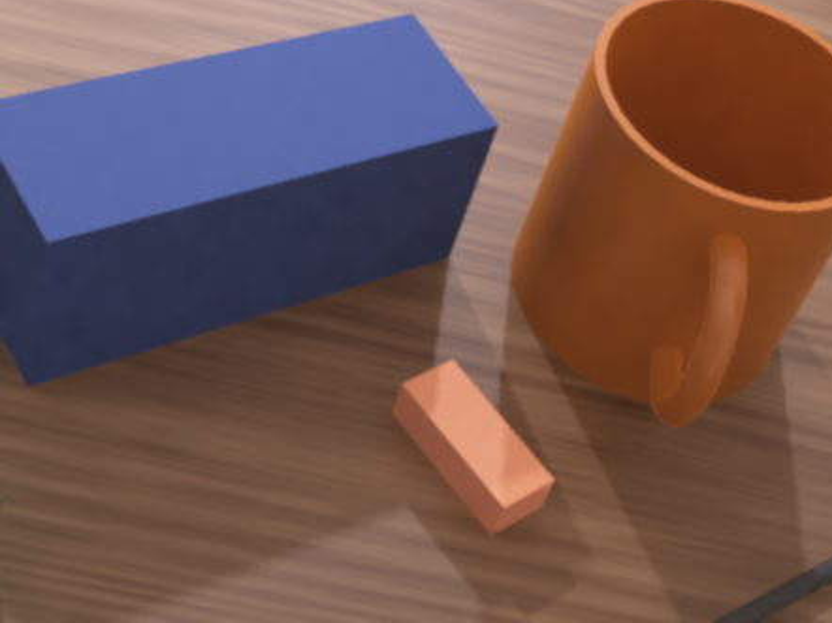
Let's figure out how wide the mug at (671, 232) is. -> approx. 8.7 cm
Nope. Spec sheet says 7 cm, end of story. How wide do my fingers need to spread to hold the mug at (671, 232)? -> 7 cm
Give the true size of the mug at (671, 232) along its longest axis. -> approx. 10.2 cm
